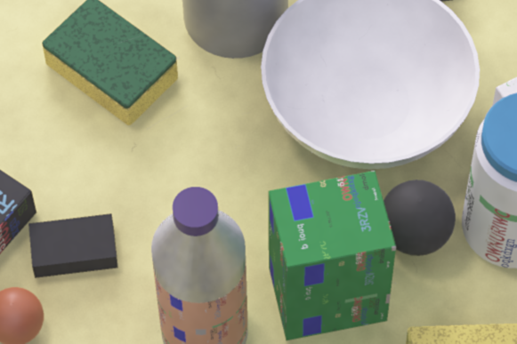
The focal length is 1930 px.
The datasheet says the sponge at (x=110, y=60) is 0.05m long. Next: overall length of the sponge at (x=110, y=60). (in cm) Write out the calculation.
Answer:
True span = 5.0 cm (as stated)
So the length is 5.0 cm.
